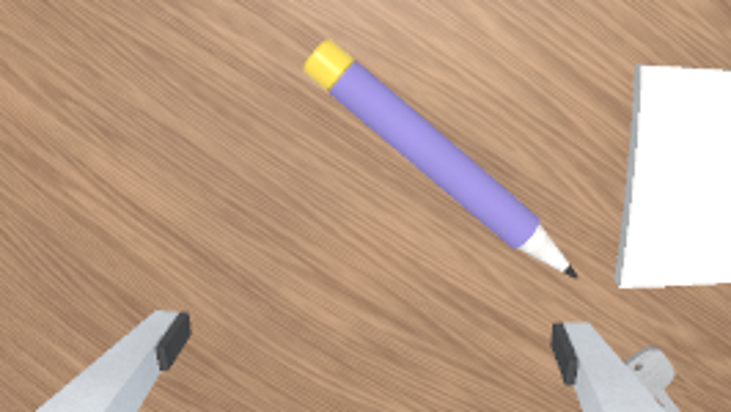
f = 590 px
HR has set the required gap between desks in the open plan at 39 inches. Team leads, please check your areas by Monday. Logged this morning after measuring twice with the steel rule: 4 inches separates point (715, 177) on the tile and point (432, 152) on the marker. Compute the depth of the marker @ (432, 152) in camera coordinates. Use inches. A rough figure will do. around 7 inches
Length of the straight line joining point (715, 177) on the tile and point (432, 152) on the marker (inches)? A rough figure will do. 4 inches
